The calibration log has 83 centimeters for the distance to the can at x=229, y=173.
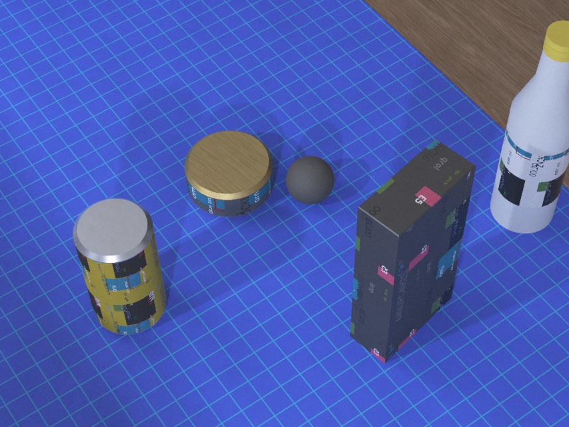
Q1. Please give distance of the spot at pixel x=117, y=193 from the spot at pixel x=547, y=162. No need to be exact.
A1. Roughly 31 centimeters

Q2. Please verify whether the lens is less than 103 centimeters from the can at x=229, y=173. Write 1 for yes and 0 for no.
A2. 1

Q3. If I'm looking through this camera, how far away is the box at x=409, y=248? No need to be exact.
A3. Roughly 67 centimeters

